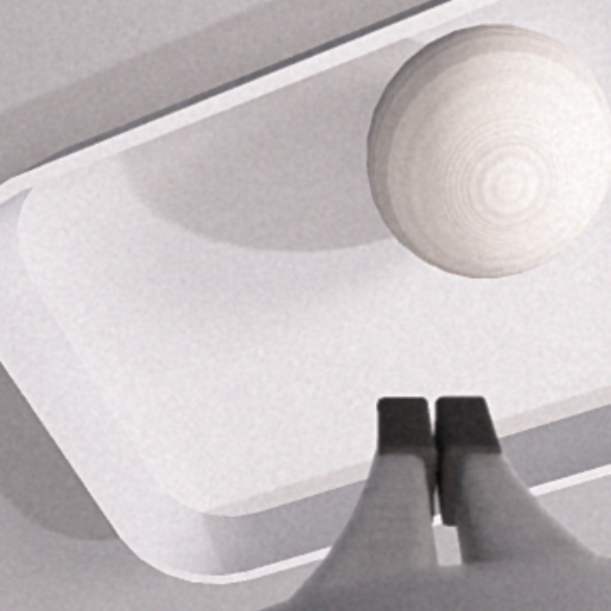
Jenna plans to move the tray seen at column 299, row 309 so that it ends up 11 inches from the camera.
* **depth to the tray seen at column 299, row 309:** 8.6 inches
